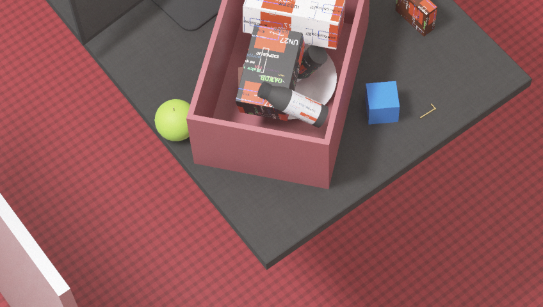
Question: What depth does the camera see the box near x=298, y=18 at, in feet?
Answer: Approximately 8 ft.

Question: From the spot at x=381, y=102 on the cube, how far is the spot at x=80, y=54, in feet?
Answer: Approximately 5 ft.

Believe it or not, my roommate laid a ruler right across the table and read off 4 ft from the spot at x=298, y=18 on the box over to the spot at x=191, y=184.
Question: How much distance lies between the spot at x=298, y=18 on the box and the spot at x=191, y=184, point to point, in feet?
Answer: 4 ft.

